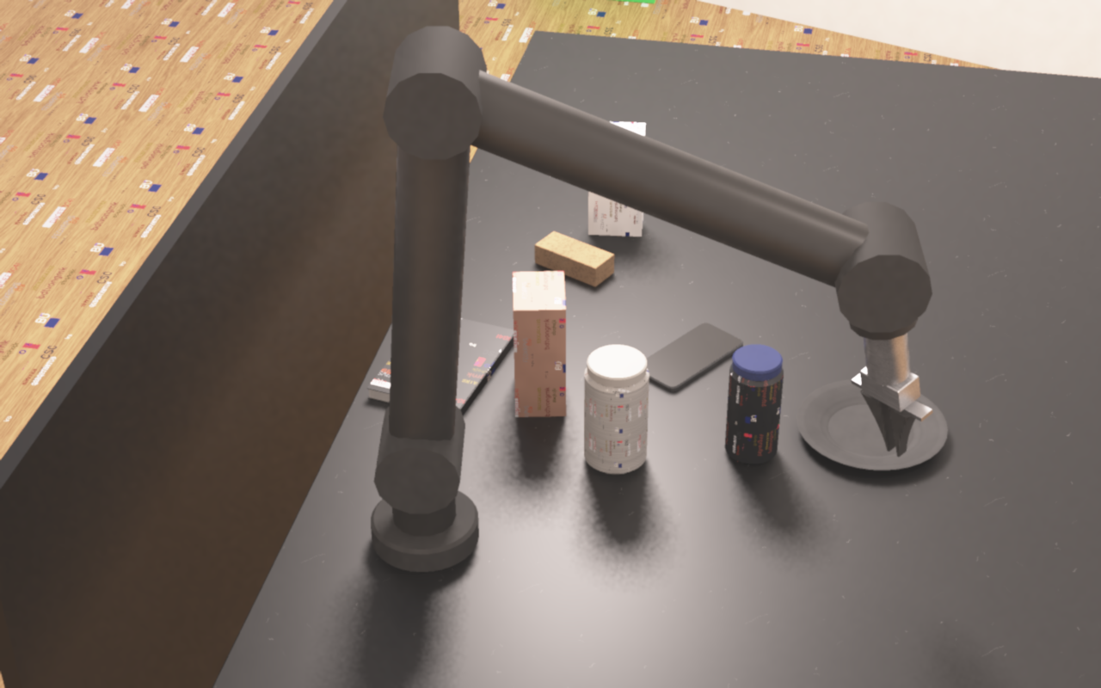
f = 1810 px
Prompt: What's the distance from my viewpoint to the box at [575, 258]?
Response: 8.5 ft

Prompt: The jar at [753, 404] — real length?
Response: 0.5 ft

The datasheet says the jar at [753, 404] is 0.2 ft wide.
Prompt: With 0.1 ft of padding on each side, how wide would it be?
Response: 0.4 ft

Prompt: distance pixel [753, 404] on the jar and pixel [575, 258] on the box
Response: 1.5 ft

